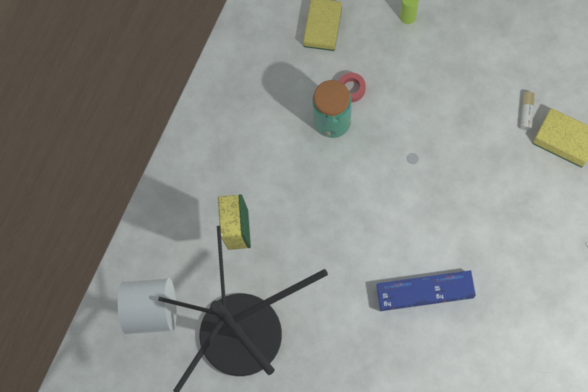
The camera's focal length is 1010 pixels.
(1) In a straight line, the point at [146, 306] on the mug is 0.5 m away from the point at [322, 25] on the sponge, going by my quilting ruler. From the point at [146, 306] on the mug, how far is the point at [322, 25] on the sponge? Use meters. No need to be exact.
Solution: 0.5 m
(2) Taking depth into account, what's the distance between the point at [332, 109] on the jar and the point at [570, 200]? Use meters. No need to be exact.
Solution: 0.3 m
